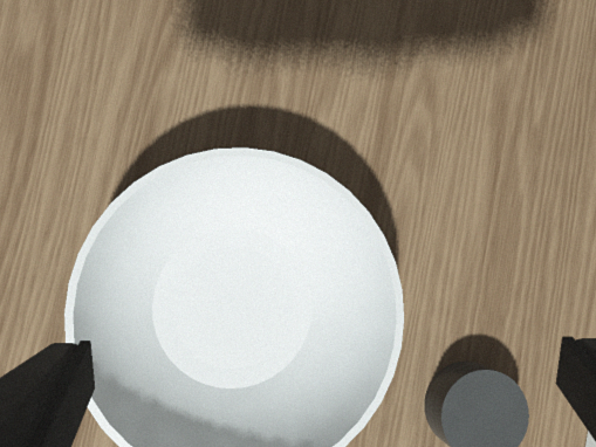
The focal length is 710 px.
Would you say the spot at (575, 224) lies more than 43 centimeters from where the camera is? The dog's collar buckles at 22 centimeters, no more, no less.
No

